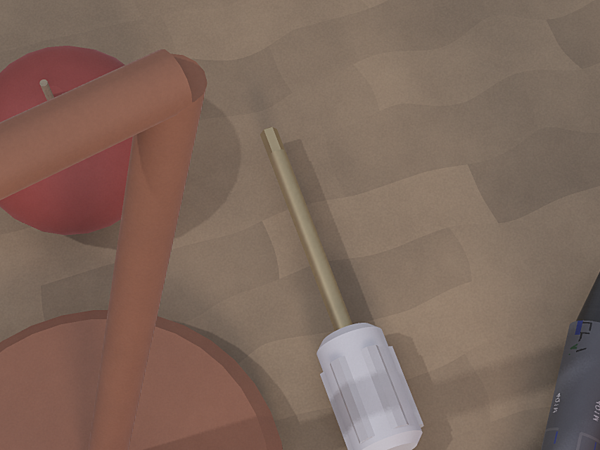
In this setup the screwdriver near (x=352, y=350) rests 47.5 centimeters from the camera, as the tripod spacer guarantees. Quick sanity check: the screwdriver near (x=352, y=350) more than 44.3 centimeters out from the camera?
Yes
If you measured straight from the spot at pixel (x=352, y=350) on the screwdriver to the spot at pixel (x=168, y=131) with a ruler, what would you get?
22 centimeters
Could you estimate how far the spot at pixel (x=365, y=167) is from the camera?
53.6 centimeters
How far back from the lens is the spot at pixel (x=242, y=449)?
46.9 centimeters
